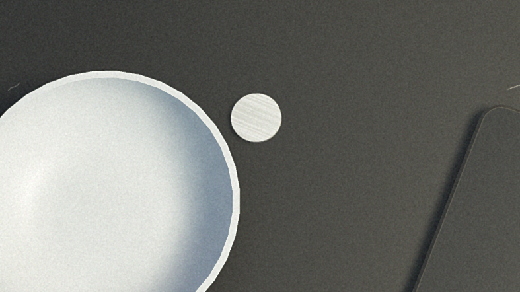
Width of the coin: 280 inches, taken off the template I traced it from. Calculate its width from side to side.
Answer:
It looks closer to 0.9 inches, so I'd double-check that 280 inches.
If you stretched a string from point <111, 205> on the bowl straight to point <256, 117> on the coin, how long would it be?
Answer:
Approx. 3 inches
